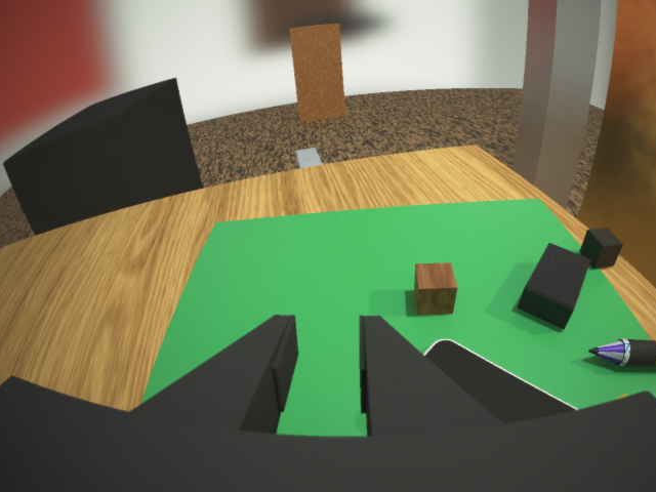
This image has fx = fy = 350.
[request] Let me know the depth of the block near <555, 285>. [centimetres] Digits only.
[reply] 19.7
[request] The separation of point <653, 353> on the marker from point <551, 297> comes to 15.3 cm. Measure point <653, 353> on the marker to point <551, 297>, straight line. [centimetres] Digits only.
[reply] 15.3
